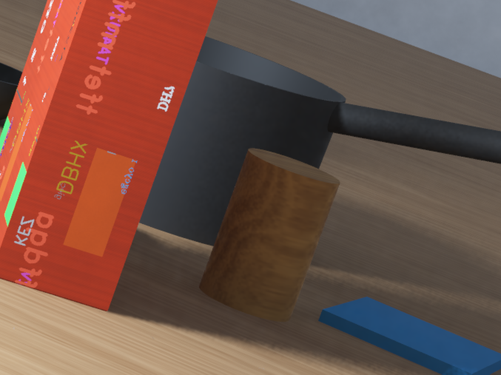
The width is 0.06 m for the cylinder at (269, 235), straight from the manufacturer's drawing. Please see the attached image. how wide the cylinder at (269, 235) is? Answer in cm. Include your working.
True size = 6.0 cm (your figure)
So the width is 6.0 cm.
